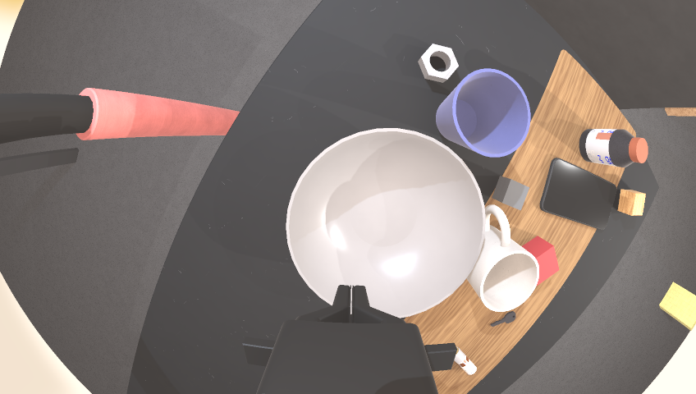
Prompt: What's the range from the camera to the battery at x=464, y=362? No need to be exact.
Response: I'd say 14 inches.

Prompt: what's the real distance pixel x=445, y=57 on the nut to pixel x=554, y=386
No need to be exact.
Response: ~100 inches

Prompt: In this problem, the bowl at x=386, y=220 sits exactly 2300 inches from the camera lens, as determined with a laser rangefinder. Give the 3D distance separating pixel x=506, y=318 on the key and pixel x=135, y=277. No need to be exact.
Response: roughly 78 inches

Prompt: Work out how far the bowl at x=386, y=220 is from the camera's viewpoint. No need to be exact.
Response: That 2300 inches doesn't fit this picture. I'd estimate 13 inches.

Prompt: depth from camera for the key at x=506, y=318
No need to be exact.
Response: Its depth is about 14 inches.

